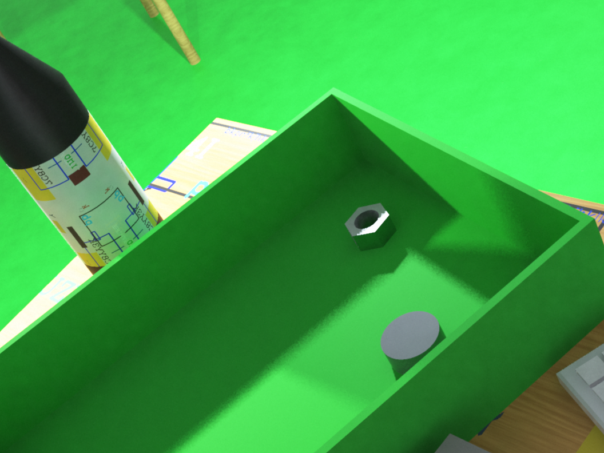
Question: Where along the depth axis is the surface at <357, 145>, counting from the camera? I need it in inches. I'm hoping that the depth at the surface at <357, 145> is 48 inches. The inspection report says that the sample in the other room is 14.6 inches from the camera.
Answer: around 36.6 inches

